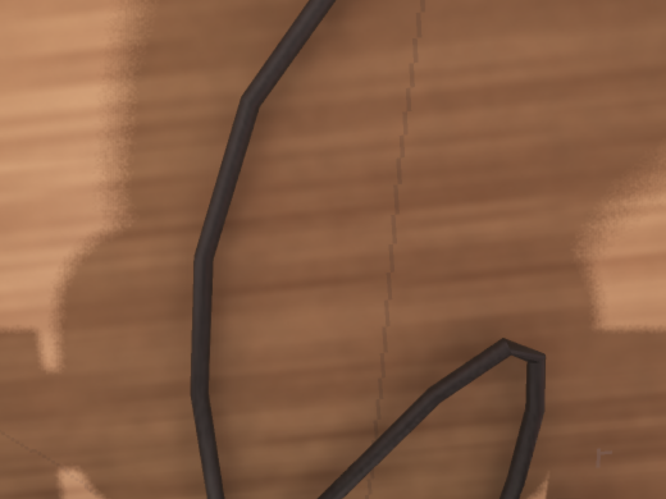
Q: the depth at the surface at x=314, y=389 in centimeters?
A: ~10.5 cm.
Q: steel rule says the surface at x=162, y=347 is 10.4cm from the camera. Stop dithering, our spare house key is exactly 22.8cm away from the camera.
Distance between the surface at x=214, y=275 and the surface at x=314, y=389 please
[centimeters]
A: ~2.9 cm.
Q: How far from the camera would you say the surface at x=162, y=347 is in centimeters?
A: 10.4 cm.
